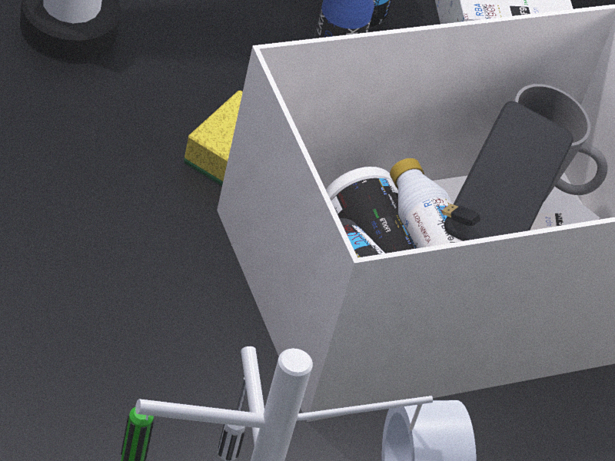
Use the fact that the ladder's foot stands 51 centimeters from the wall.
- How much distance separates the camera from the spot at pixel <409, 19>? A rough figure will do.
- Approx. 216 centimeters.
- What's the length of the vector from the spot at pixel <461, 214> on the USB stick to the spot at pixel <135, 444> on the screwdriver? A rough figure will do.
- Approx. 45 centimeters.
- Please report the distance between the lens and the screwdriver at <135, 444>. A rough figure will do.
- Approx. 143 centimeters.
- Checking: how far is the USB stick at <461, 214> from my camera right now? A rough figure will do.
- Approx. 175 centimeters.
